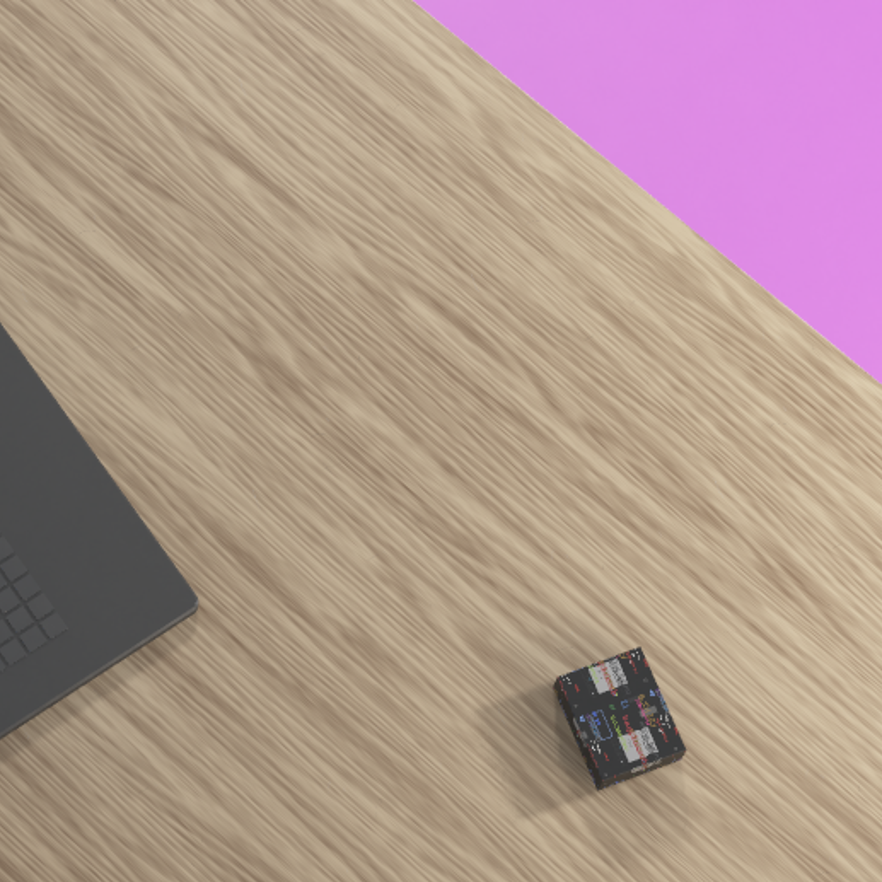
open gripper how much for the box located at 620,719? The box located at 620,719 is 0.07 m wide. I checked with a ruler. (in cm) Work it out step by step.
Actual size ≈ 7.0 cm (given)
Answer: 7.0 cm
